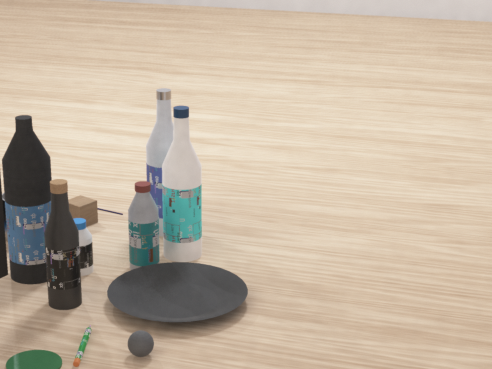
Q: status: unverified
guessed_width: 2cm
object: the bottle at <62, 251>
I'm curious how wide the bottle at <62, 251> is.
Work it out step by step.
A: Distance ≈ 187.1 cm
Edge pixels: (44, 245), (78, 243)
Apparent size = √((78 − 44)² + (245 − 243)²) = 34 px
Focal length ≈ 1070 px
True size = distance × apparent size ÷ focal length = 187.1 × 34 ÷ 1070 = 5.9 cm
